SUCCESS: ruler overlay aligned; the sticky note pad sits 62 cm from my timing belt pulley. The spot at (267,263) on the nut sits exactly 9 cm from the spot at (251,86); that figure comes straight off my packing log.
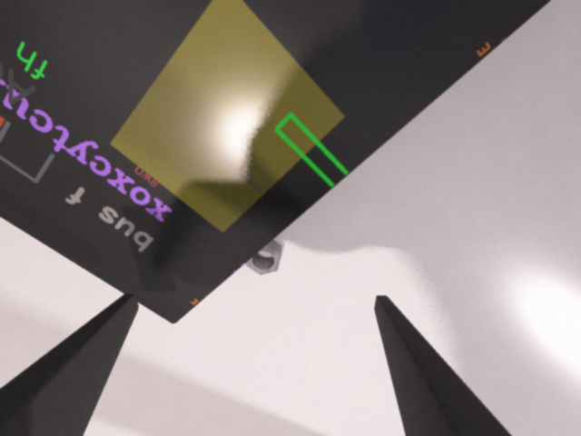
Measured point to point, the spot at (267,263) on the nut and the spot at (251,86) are 9 cm apart.
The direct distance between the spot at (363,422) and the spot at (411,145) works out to 21 cm.
